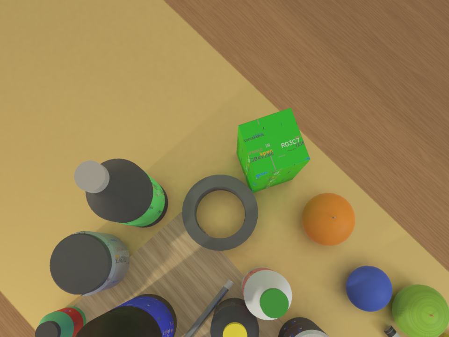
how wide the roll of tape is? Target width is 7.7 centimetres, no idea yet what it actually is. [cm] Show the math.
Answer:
Depth ≈ 71.6 cm
Edges: (182, 212), (257, 212)
Size in pixels = 257 − 182 = 75 px
Focal length ≈ 490 px
True size = depth × size in pixels ÷ focal length = 71.6 × 75 ÷ 490 = 11.0 cm
